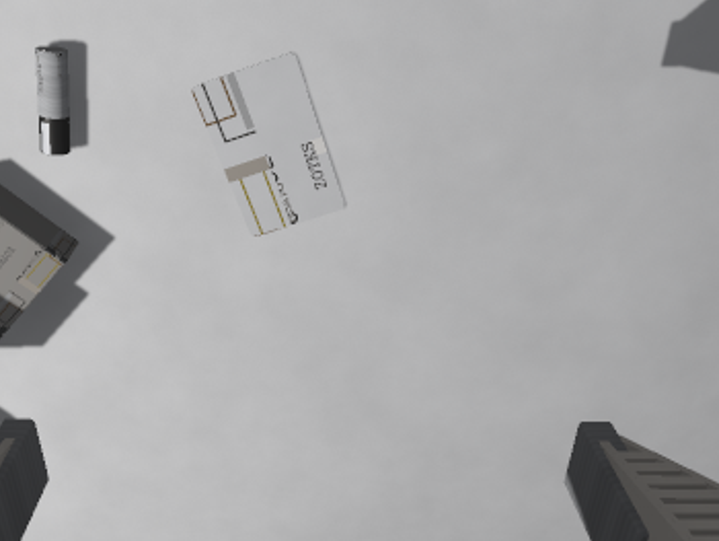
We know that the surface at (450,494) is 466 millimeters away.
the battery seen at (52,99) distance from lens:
301 millimeters
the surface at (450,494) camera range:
466 millimeters
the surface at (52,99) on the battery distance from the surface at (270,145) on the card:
107 millimeters
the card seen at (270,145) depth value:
336 millimeters
